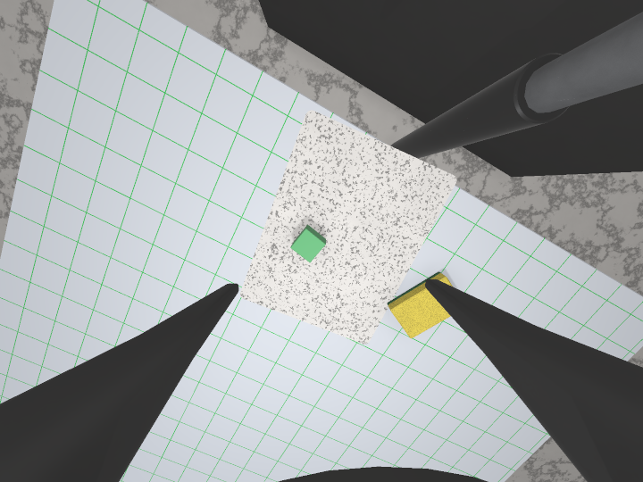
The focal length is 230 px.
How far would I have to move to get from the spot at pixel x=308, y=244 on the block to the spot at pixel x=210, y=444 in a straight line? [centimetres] about 53.3 cm
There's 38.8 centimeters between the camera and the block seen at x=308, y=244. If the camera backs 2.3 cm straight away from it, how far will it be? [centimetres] 41.1 cm
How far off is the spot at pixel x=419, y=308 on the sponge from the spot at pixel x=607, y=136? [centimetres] about 68.2 cm
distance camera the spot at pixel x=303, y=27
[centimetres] about 81.7 cm
